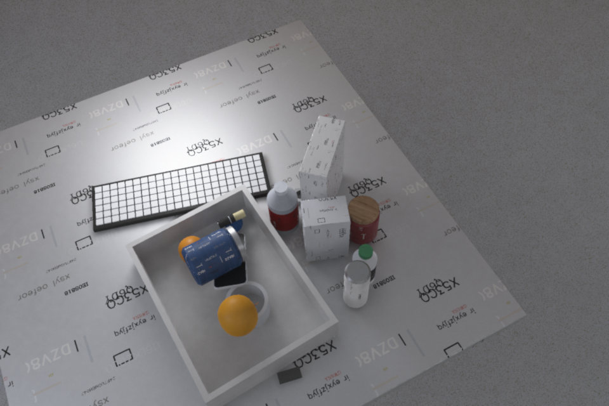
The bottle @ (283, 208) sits 126.4 centimeters from the camera.
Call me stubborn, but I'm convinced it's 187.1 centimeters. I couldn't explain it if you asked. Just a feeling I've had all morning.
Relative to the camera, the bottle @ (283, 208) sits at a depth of 126.4 centimeters.
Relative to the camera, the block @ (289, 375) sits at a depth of 116.7 centimeters.
